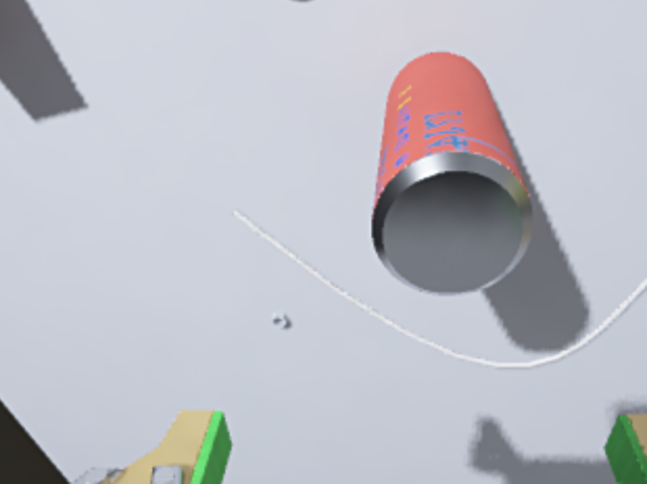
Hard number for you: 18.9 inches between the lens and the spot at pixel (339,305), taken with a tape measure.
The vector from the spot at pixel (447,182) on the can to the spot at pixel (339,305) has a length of 11 inches.
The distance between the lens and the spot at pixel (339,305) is 18.9 inches.
